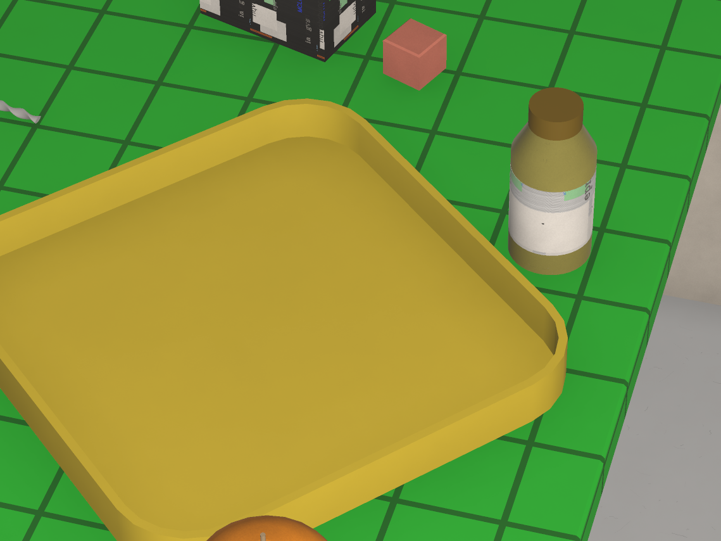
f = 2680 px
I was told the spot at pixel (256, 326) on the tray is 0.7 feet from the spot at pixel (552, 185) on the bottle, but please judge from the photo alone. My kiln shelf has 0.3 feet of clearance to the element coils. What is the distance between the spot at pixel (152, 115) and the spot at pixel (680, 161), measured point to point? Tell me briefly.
Close to 1 foot.
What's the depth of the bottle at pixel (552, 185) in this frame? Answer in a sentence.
I'd estimate 4.8 feet.
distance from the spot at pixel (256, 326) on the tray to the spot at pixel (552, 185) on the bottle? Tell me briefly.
Around 0.6 feet, point to point.
